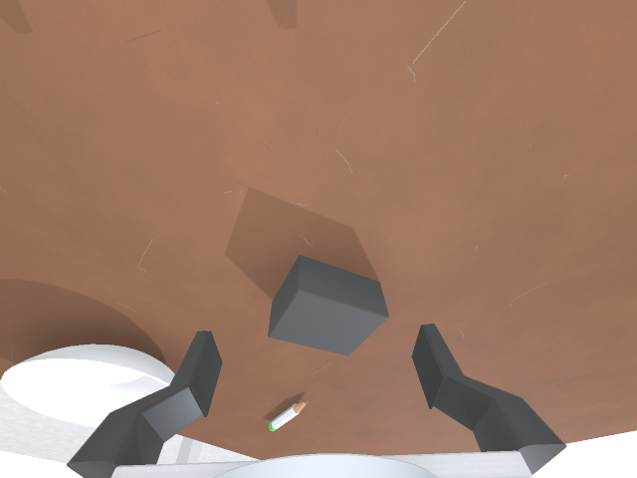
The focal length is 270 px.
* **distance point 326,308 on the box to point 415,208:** 3 in
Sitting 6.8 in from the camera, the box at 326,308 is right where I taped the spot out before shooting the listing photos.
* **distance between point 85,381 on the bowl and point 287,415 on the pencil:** 8.7 in
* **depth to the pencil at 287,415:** 13.4 in
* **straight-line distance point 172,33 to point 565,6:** 6.3 in
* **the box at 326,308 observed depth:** 6.8 in
